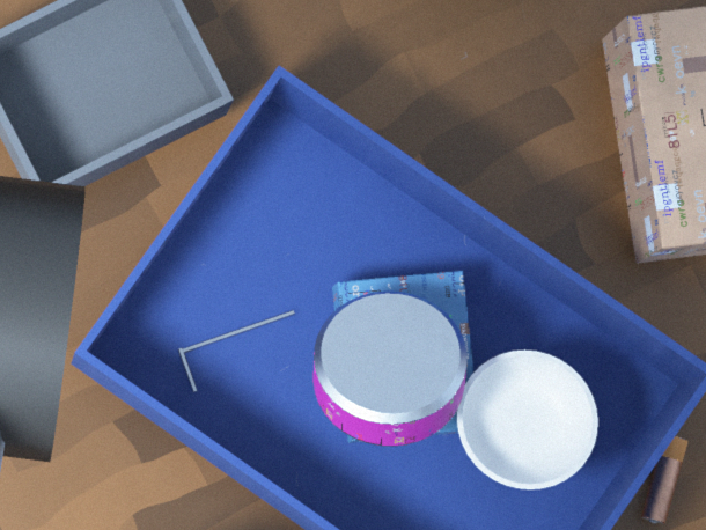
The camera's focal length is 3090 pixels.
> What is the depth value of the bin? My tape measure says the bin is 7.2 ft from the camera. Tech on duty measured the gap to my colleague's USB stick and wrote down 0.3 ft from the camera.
7.2 ft
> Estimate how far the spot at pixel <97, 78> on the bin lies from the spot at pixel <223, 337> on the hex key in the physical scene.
about 0.7 ft
